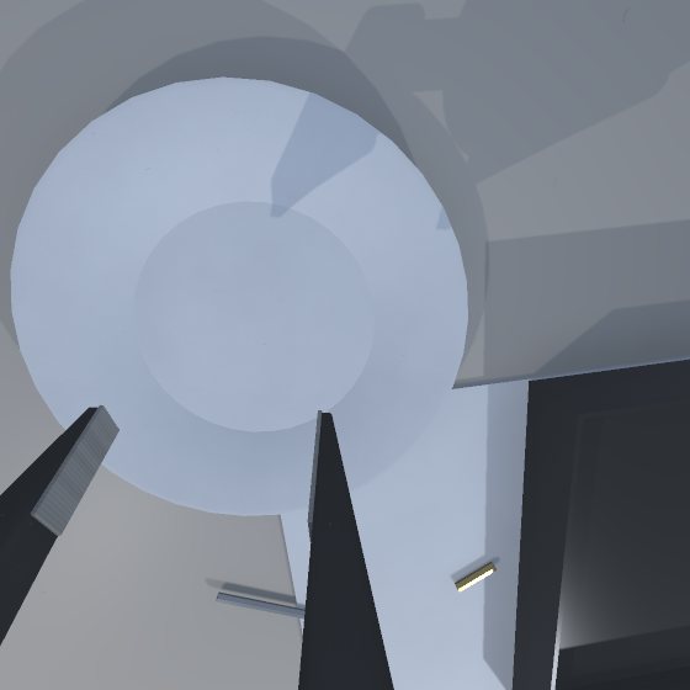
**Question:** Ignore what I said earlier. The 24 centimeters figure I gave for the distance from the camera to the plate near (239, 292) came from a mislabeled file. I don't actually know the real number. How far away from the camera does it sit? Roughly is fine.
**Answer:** about 19 centimeters

